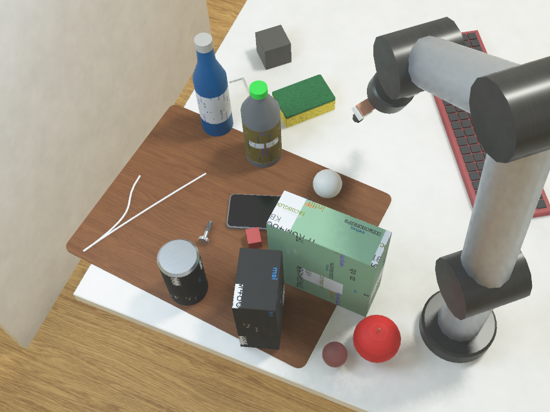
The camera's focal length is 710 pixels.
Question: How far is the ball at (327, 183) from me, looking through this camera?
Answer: 1233 millimetres.

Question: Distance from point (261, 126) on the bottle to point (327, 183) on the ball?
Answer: 152 millimetres.

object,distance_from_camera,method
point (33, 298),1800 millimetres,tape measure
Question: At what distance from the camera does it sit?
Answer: 1800 millimetres.

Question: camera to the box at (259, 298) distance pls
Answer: 1027 millimetres.

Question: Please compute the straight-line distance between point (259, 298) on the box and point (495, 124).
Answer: 451 millimetres.

